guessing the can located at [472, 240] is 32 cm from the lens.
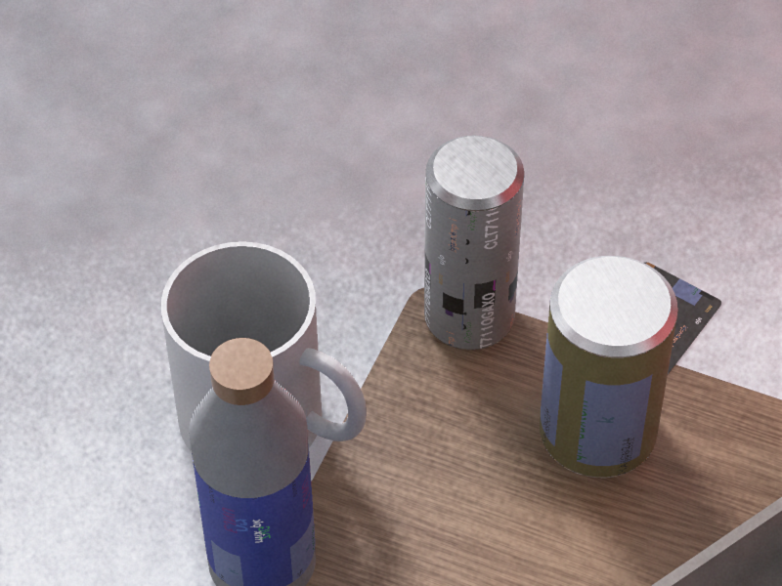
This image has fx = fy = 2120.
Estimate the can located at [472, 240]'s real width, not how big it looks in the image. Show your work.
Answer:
Depth ≈ 116.4 cm
Endpoints: (425, 242), (519, 243)
Span in pixels = √((519 - 425)² + (243 - 242)²) = 94 px
Real span = depth · span in pixels / focal length = 116.4 · 94 / 2120 = 5.2 cm
